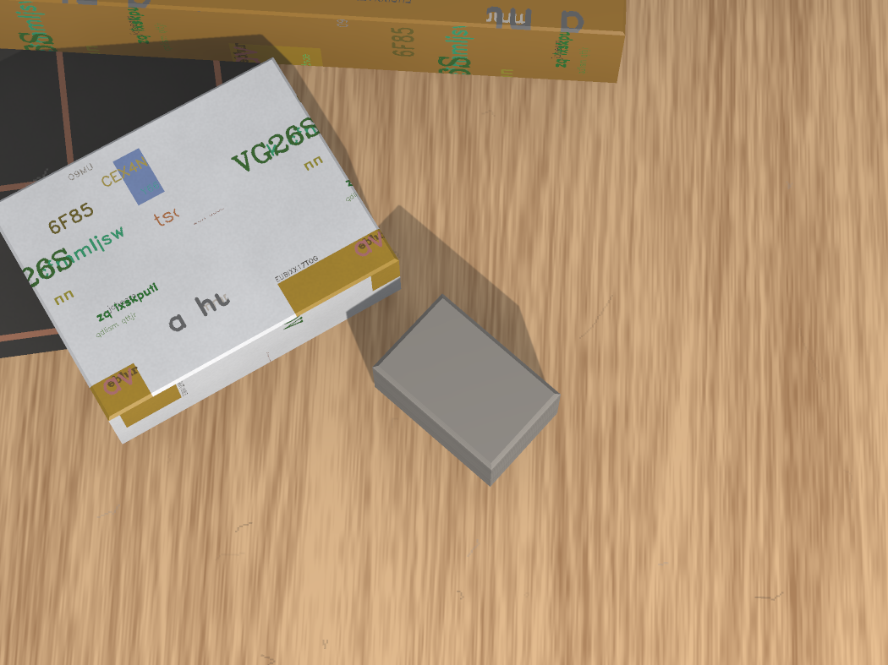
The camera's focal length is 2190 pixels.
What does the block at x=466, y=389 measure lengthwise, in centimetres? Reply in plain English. It measures roughly 4.5 cm.
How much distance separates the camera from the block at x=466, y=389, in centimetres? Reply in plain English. I'd say 59 cm.
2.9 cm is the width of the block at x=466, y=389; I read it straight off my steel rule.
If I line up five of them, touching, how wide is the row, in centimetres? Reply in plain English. That comes to 14.5 cm.
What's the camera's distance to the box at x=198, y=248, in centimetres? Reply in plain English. 55.3 cm from the camera.
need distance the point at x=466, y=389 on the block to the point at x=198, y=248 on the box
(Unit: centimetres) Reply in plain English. It comes to 7.7 cm.
